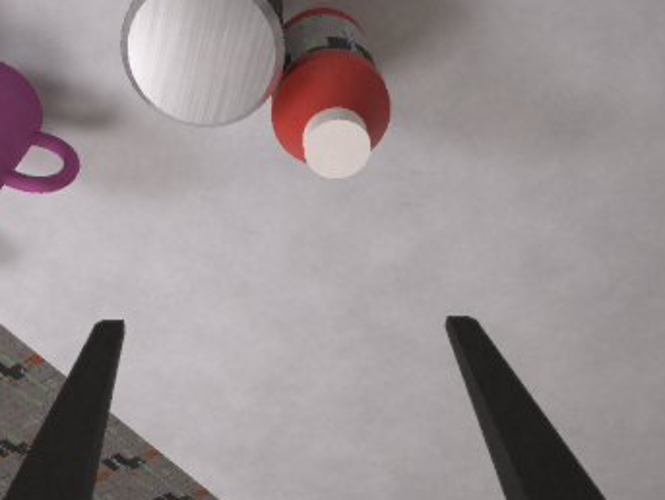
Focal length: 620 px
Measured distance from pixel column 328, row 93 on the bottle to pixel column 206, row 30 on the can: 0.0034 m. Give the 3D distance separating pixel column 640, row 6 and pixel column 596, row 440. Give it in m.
Roughly 0.409 m in a straight line.
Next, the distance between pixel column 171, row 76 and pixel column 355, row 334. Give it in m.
~0.311 m
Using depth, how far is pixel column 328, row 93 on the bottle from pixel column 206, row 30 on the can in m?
About 0.064 m, going by the photo. Is 0.0034 m a typo?
